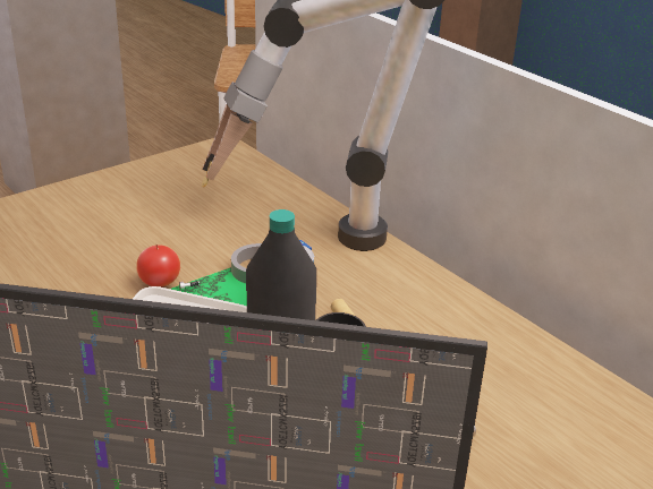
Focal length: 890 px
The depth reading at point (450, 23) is 371.6 centimeters.
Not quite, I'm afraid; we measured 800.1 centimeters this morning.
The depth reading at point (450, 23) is 800.1 centimeters.
